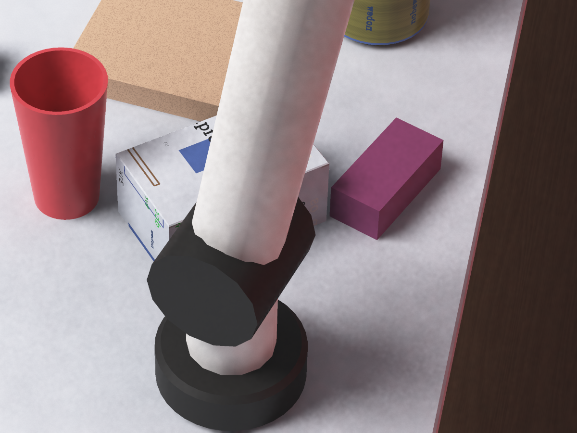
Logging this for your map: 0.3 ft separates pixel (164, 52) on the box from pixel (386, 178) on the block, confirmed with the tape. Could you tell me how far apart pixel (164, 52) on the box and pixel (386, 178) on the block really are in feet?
0.3 ft
